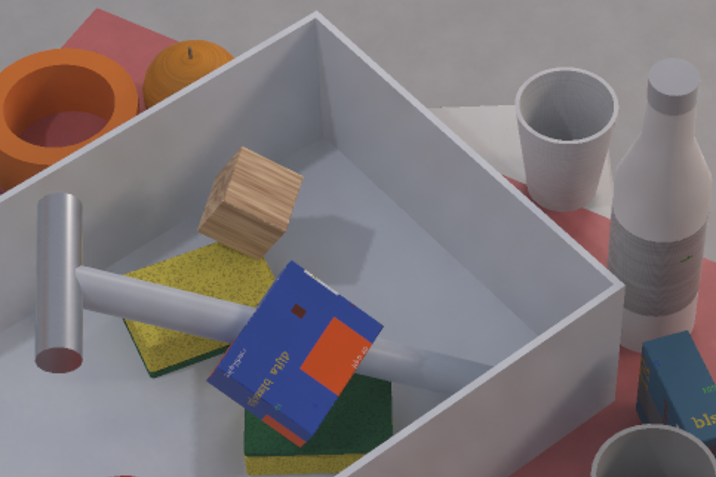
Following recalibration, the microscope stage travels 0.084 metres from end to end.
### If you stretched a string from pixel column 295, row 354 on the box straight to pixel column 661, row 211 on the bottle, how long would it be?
About 0.24 metres

